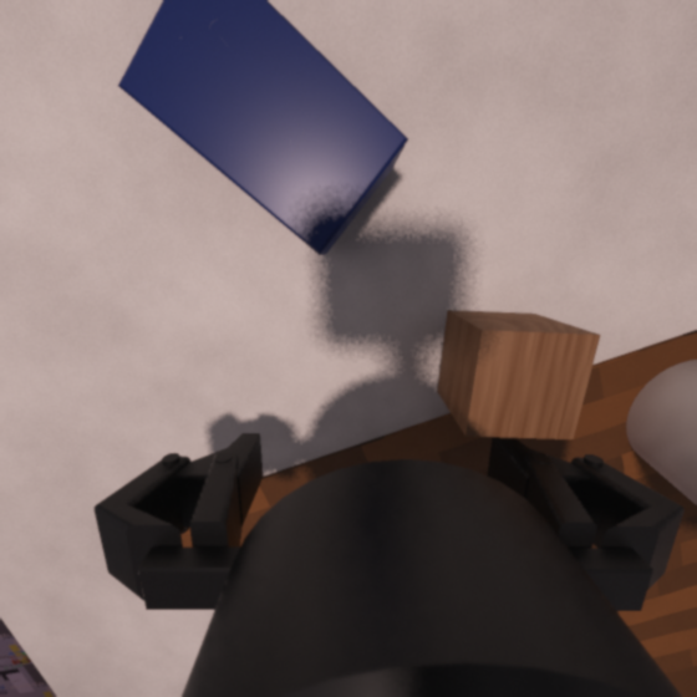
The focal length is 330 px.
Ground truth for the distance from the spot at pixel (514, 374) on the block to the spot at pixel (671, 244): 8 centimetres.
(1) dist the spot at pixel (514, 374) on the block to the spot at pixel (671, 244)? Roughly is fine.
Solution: 8 centimetres
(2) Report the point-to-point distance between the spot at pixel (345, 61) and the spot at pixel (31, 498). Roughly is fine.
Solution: 20 centimetres
